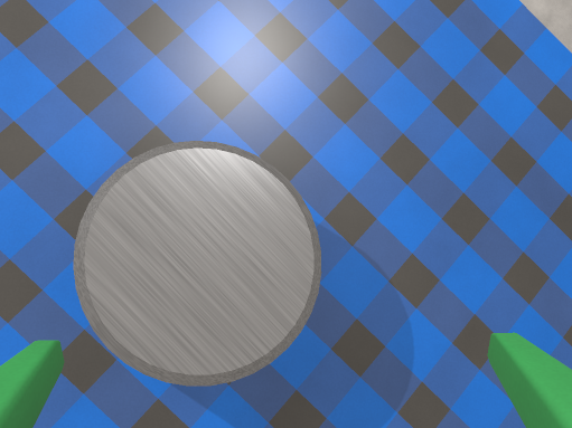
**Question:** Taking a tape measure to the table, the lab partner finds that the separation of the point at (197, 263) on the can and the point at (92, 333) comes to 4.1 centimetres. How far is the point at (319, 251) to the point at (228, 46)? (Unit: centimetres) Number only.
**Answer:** 7.5

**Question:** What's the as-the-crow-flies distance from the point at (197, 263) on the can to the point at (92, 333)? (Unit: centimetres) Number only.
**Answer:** 4.1

